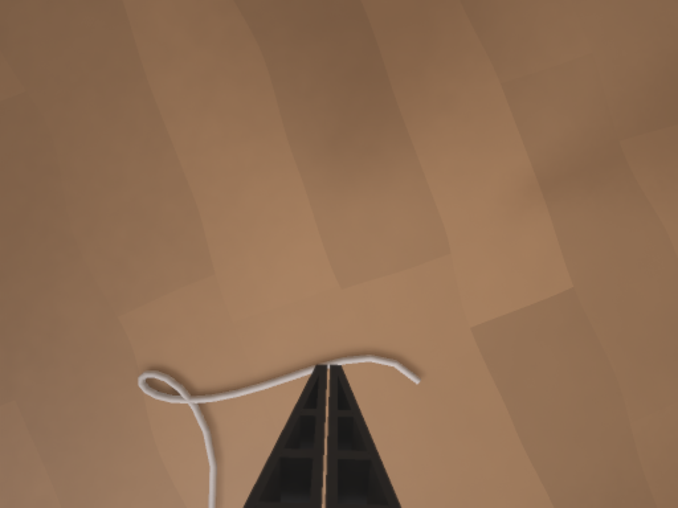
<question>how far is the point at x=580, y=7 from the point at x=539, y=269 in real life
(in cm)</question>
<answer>14.1 cm</answer>
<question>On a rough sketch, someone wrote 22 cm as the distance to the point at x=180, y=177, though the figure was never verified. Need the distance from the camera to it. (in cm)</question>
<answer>20.7 cm</answer>
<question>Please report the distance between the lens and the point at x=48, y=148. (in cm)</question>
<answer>20.3 cm</answer>
